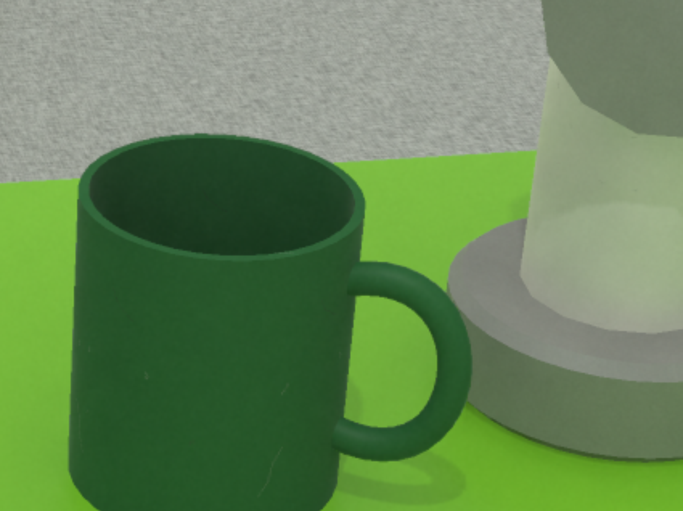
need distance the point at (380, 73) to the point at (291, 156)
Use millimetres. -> 1984 millimeters
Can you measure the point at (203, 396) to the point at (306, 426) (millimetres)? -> 35 millimeters
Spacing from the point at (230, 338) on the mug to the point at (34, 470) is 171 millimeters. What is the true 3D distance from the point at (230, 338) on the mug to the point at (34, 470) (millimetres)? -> 171 millimeters
